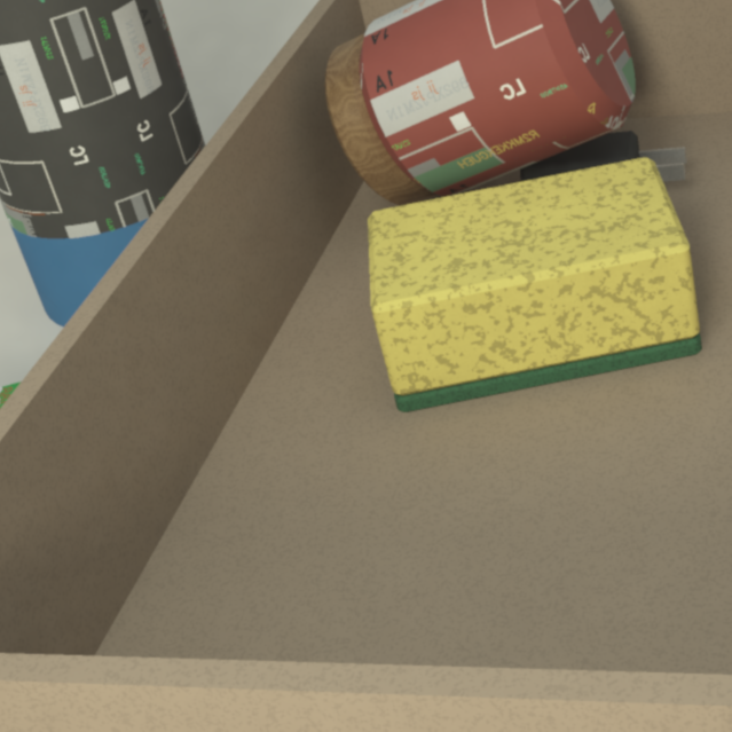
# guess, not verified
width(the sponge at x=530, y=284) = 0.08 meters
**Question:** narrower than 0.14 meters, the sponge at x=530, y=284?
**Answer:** yes

